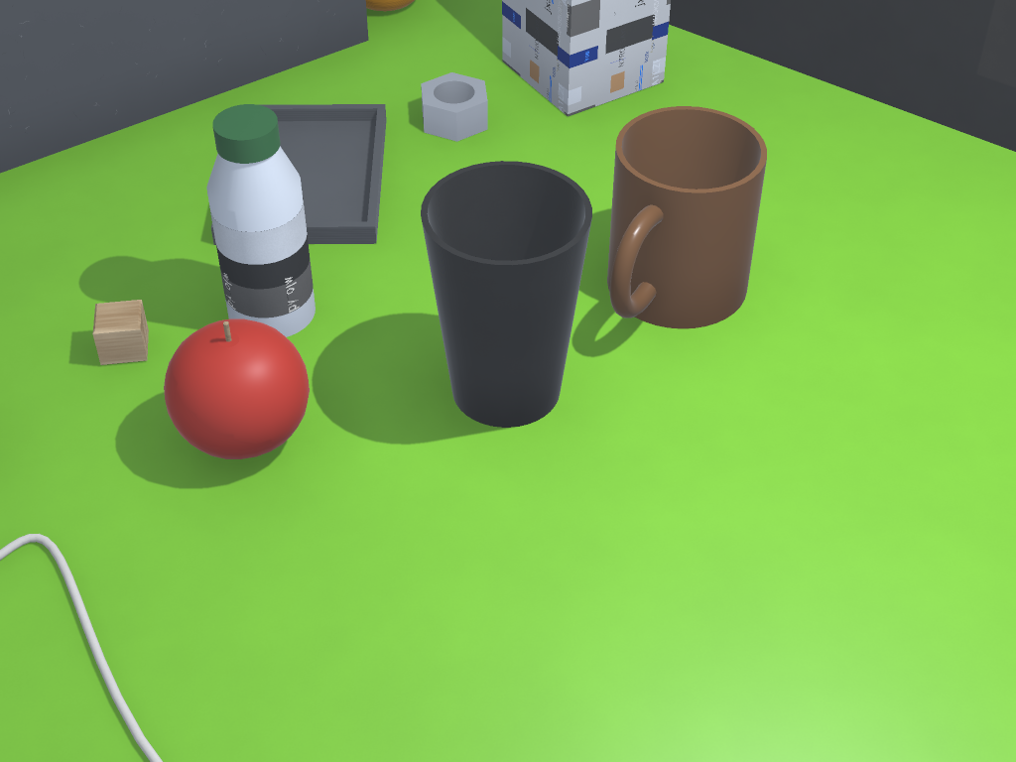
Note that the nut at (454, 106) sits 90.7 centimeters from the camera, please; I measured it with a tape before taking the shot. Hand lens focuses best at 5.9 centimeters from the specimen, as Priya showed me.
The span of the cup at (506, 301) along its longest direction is 12.9 centimeters.
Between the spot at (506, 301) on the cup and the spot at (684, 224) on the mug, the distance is 12.5 centimeters.
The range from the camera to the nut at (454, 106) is 90.7 centimeters.
